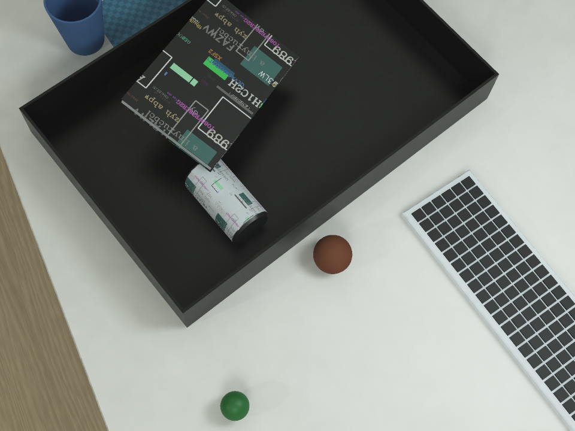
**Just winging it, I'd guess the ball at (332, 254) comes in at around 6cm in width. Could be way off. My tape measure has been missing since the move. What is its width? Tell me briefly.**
I'd estimate 5cm.

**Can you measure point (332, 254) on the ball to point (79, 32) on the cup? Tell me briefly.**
About 52cm, straight-line.

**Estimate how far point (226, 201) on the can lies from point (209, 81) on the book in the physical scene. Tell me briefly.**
Straight line: 18cm.

